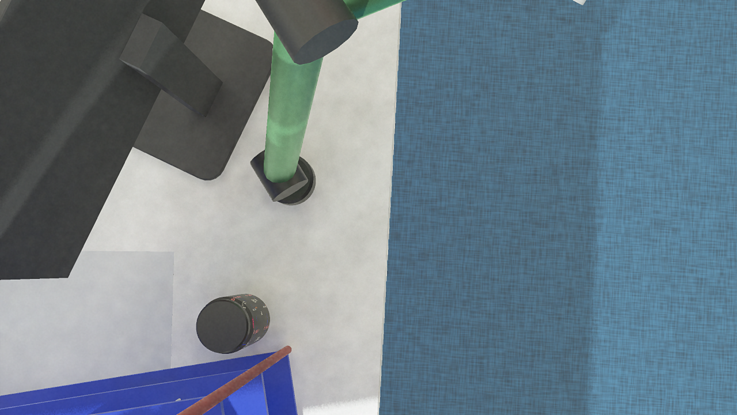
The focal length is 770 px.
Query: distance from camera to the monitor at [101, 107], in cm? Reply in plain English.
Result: About 84.4 centimeters.
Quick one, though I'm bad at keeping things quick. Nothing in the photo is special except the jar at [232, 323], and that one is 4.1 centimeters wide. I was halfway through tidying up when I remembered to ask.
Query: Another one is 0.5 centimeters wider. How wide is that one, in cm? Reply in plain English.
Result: That would be 4.6 centimeters.
